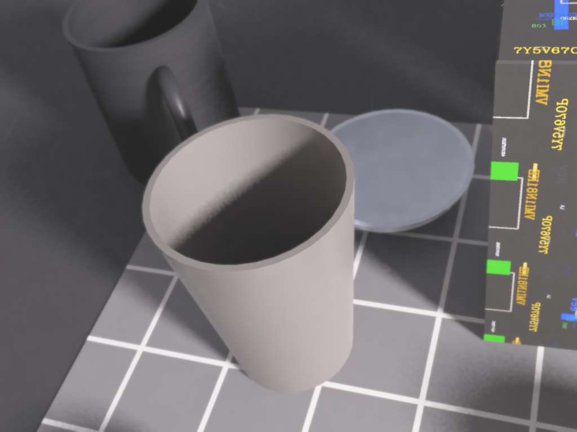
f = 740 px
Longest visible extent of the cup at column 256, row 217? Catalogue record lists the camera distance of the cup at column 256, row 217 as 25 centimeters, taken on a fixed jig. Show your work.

Distance ≈ 25.0 cm (your figure)
Opposite edges: (204, 130), (352, 341)
Size in pixels = √((352 - 204)² + (341 - 130)²) = 258 px
Physical size = distance × size in pixels / focal length = 25.0 × 258 / 740 = 8.7 cm
